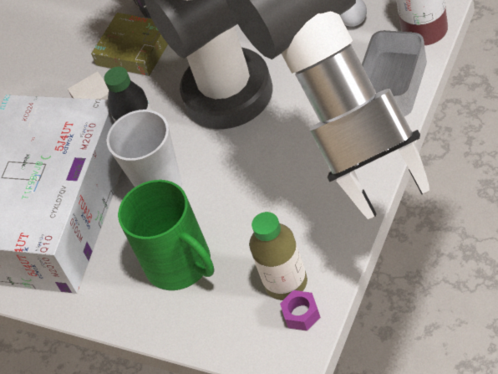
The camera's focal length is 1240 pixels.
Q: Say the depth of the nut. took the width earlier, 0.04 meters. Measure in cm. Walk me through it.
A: Physical size = 4.0 cm, as given
Endpoints: (284, 315), (316, 305)
Size in pixels = √((316 − 284)² + (315 − 305)²) = 34 px
Distance from the camera = focal length × physical size / size in pixels = 1240 × 4.0 / 34 = 145.9 cm
